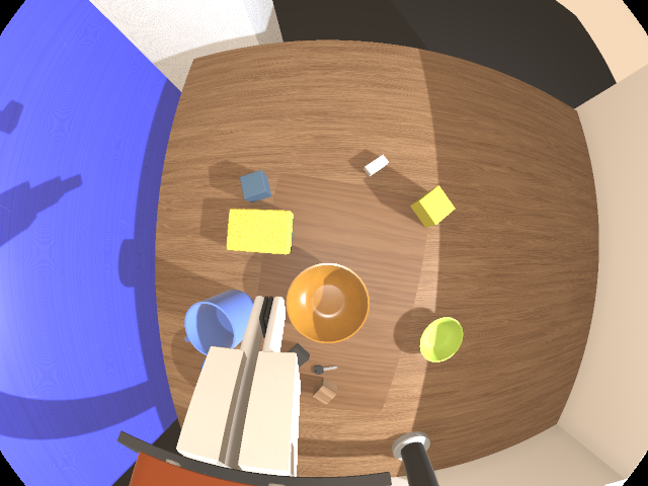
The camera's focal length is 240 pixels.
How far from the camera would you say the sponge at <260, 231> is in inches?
15.1 inches
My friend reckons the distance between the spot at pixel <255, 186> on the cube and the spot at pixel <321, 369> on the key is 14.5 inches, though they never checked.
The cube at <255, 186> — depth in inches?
14.9 inches
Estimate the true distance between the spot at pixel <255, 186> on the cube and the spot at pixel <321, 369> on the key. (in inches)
13.7 inches
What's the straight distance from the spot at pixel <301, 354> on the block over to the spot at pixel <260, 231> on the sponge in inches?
8.8 inches
